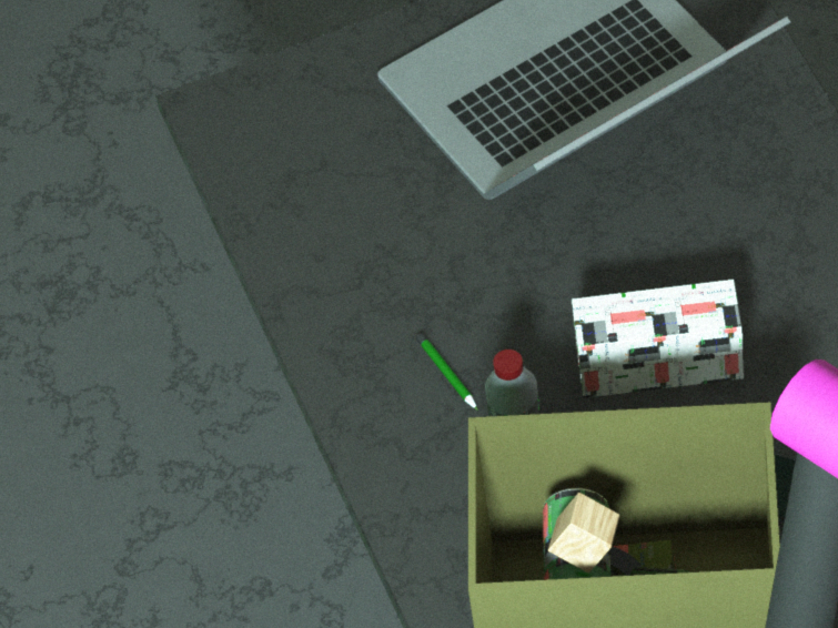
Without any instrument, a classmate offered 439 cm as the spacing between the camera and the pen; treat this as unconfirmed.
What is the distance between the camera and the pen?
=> 398 cm
